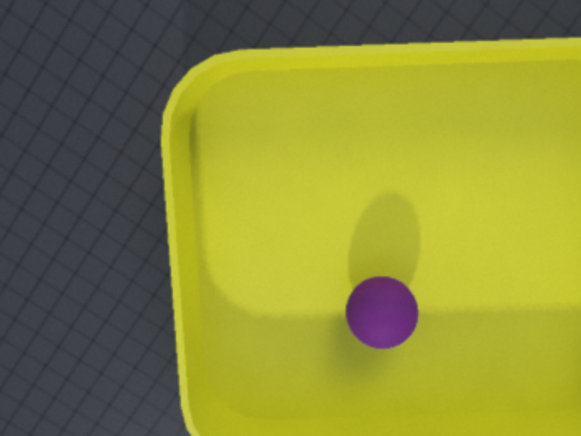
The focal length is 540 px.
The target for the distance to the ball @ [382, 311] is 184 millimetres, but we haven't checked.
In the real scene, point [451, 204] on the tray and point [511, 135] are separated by 33 millimetres, point to point.
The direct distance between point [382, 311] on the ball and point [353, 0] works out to 113 millimetres.
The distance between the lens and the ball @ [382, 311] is 187 millimetres.
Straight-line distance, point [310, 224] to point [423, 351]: 69 millimetres.
